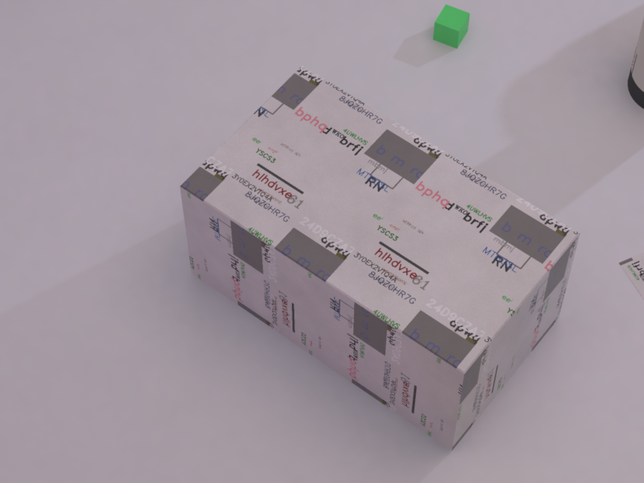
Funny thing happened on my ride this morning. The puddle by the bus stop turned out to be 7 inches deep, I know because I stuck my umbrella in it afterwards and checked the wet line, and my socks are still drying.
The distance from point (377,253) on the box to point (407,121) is 7 inches.
